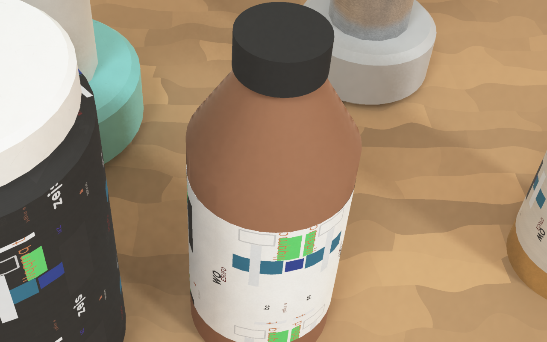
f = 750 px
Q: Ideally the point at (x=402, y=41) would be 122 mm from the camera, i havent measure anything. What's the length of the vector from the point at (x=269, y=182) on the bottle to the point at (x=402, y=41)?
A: 200 mm
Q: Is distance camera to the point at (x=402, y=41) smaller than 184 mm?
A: no
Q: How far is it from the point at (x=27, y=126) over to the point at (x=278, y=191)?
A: 77 mm
